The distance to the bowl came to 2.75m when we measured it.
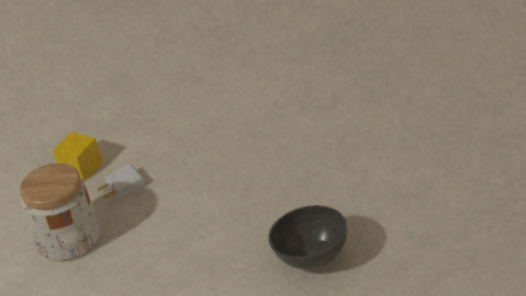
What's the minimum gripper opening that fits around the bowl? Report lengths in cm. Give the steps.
Distance from the camera ≈ 275.0 cm (from the question)
Edge pixels: (271, 250), (346, 225)
Size in pixels = √((346 − 271)² + (250 − 225)²) = 79 px
Focal length ≈ 2820 px
Real size = distance from the camera × size in pixels / focal length = 275.0 × 79 / 2820 = 7.7 cm
